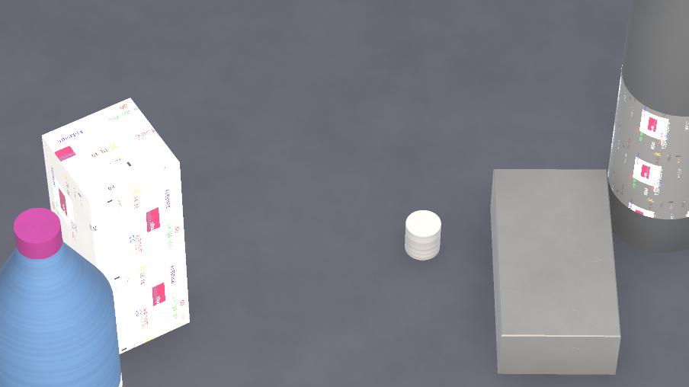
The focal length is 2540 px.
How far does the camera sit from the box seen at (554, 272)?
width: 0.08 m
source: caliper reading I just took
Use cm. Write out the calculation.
Physical span = 8.0 cm (as stated)
Edge pixels: (493, 274), (614, 269)
Span in the image = √((614 − 493)² + (274 − 269)²) = 121 px
Distance from the camera = focal length × physical span / span in the image = 2540 × 8.0 / 121 = 167.9 cm
